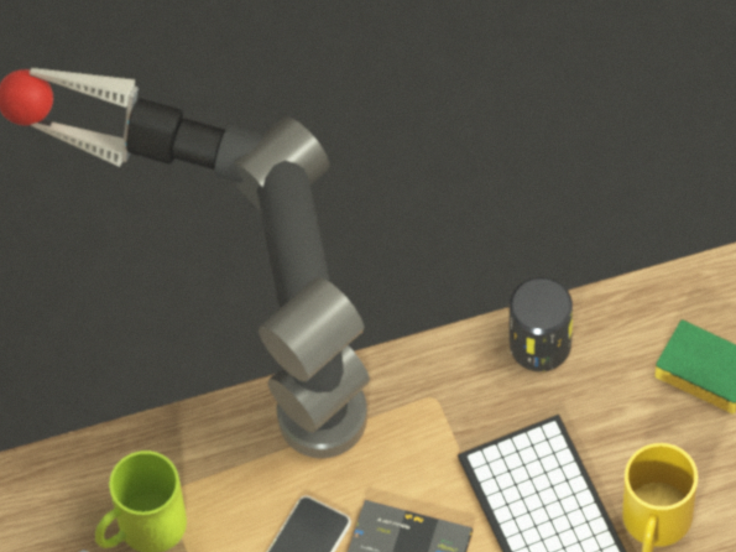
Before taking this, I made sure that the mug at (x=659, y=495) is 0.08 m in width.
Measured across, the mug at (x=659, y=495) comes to 0.08 m.
